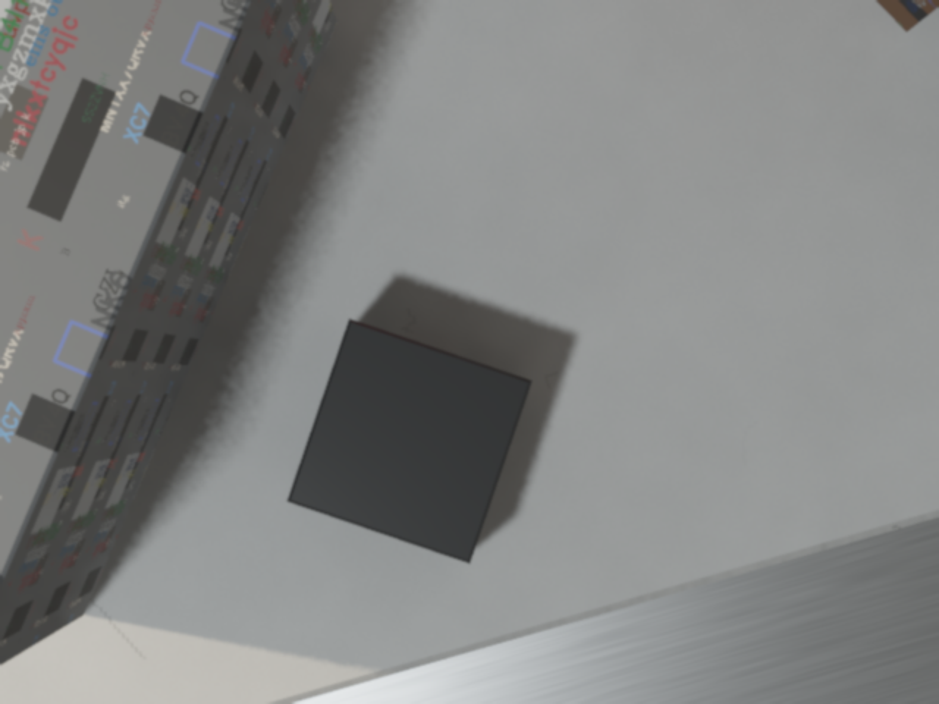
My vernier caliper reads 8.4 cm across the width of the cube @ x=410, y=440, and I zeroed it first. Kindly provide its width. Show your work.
True span = 8.4 cm (given)
Answer: 8.4 cm
